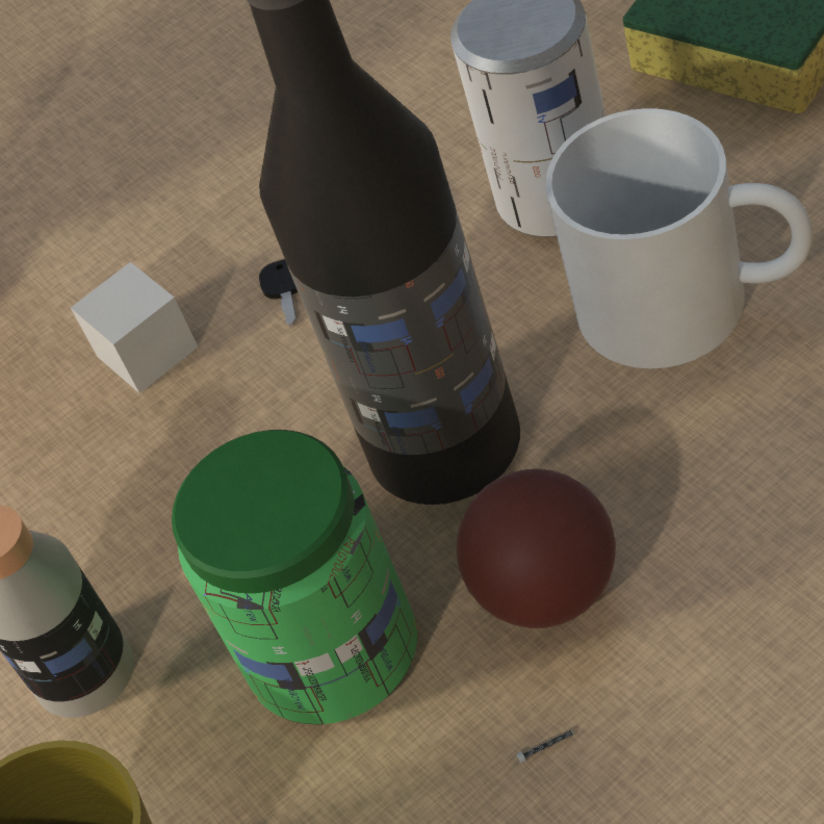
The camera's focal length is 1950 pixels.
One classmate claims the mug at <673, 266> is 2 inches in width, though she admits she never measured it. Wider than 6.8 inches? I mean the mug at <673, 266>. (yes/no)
no
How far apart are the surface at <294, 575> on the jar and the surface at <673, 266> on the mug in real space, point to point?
Looks like 9.5 inches.
